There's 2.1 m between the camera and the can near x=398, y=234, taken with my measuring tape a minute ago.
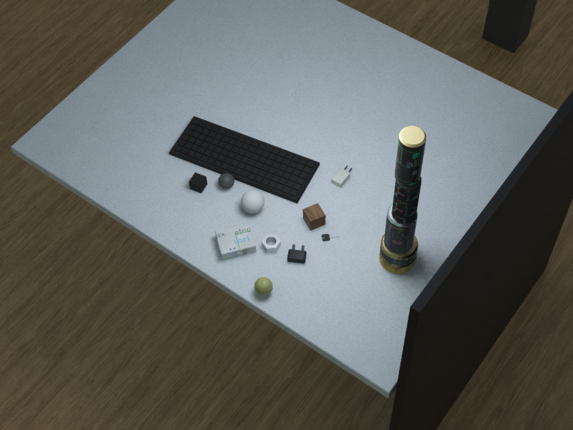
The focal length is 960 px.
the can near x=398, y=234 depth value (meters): 2.1
